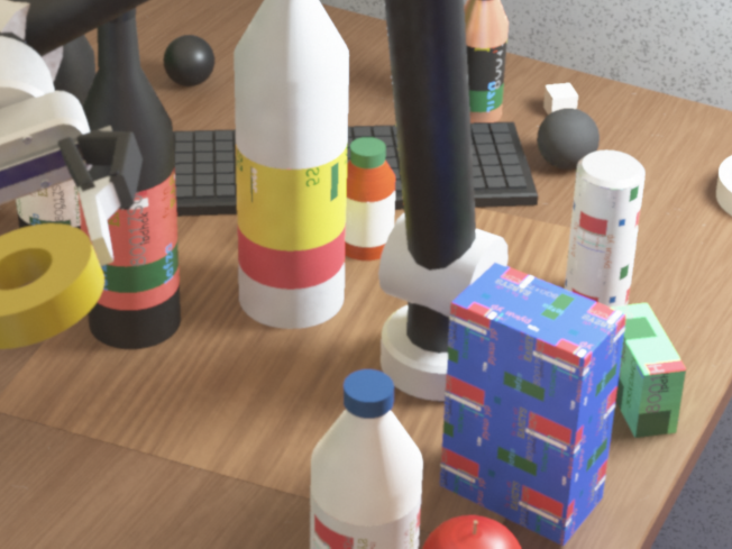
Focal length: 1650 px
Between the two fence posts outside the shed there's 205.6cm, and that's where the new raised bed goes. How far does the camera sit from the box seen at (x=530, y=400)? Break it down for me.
True size: about 17.7 cm
Edge pixels: (511, 520), (542, 281)
Size in the image = sqrt((542 - 511)^2 + (520 - 281)^2) = 241 px
Depth = focal length * true size / size in the image = 1650 * 17.7 / 241 = 121.2 cm
